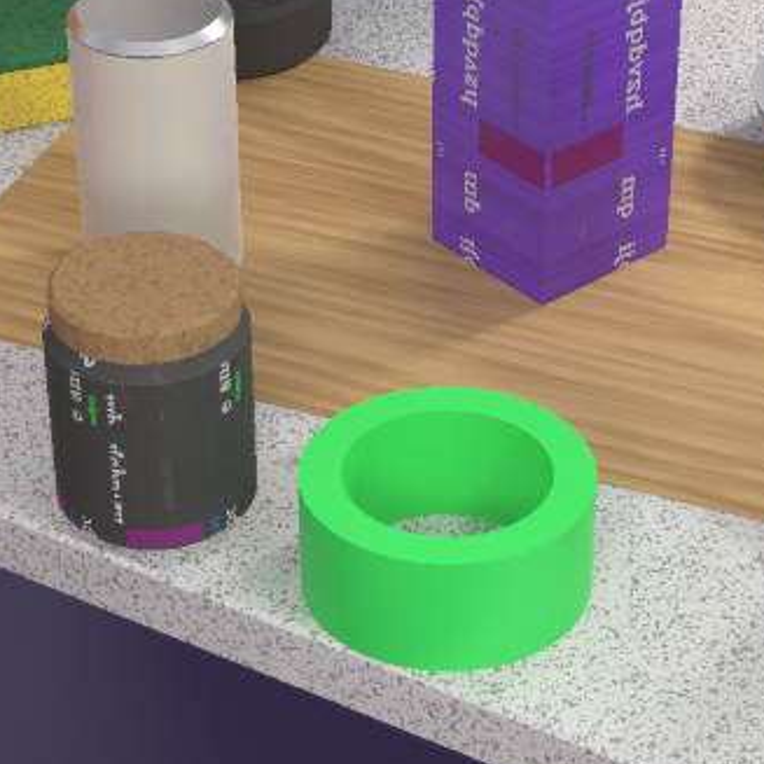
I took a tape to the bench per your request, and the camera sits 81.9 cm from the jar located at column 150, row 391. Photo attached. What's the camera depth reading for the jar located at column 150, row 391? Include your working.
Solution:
Distance from the camera ≈ 81.9 cm (your figure)
Answer: 81.9 cm
